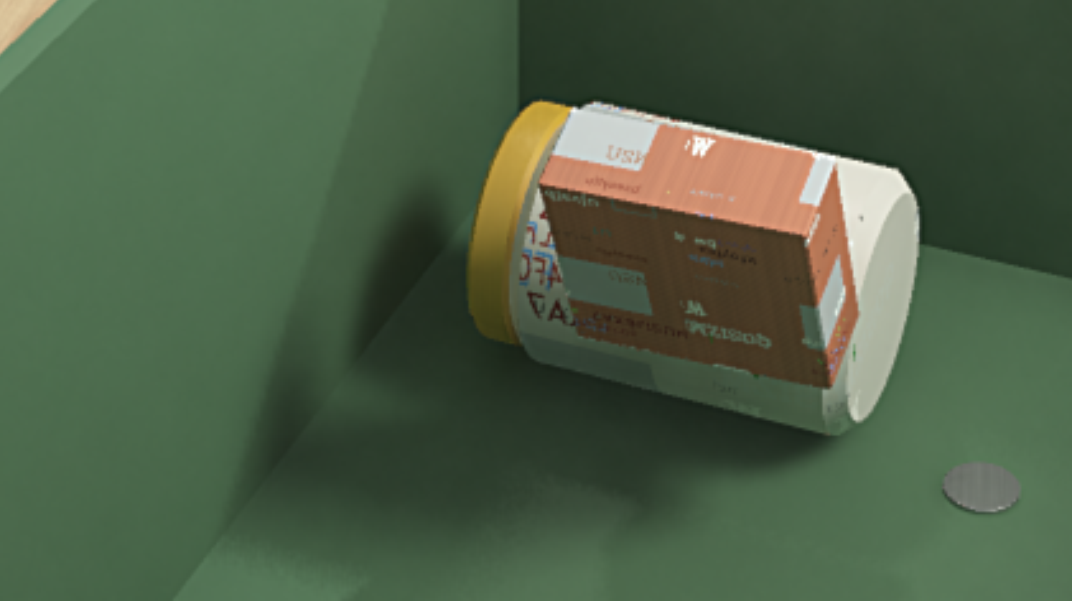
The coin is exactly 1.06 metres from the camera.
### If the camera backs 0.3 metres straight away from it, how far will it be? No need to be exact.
1.36 metres.

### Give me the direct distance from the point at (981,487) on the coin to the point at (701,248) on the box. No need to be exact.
0.14 metres.

